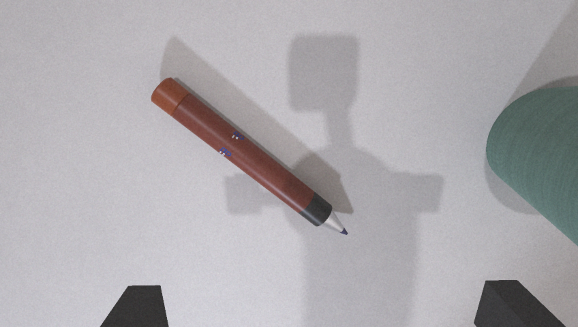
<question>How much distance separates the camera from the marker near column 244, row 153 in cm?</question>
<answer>~17 centimeters</answer>
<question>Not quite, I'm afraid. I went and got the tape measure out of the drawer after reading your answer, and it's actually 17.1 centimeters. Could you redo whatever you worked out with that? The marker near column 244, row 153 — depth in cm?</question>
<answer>17.1 centimeters</answer>
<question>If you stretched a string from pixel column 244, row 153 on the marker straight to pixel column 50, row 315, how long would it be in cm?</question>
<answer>~21.9 centimeters</answer>
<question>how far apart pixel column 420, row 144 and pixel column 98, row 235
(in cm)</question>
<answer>~23.3 centimeters</answer>
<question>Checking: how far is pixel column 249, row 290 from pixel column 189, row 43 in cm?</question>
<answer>~18.1 centimeters</answer>
